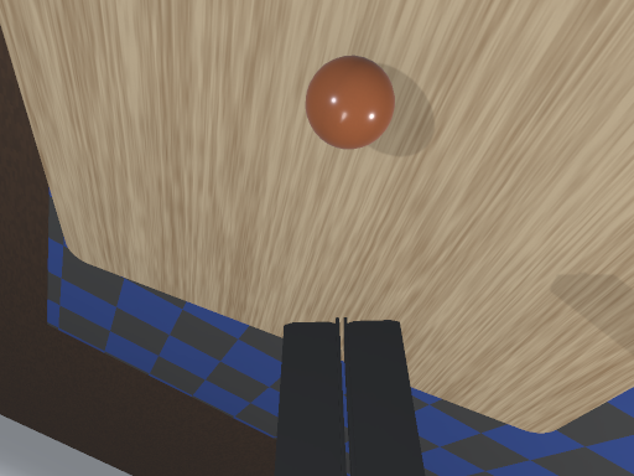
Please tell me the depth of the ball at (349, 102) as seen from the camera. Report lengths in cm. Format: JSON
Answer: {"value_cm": 17.1}
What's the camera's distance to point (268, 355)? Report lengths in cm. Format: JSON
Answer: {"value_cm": 40.5}
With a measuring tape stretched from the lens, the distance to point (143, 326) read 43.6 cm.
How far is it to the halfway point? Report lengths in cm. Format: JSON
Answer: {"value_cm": 21.8}
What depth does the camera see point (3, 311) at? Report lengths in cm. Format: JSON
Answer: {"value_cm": 213.3}
